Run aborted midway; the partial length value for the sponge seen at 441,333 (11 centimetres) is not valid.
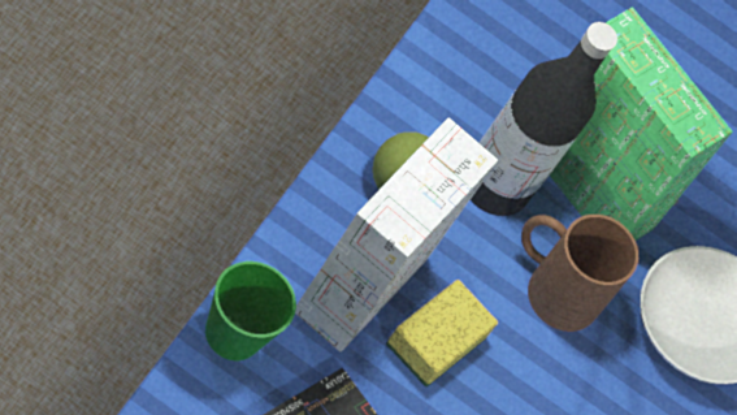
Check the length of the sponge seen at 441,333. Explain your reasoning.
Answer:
Distance: about 358.0 cm
Edge pixels: (403, 364), (479, 302)
Span in the image = sqrt((479 - 403)^2 + (364 - 302)^2) = 98 px
Focal length: about 3640 px
True span = distance * span in the image / focal length = 358.0 * 98 / 3640 = 9.6 cm
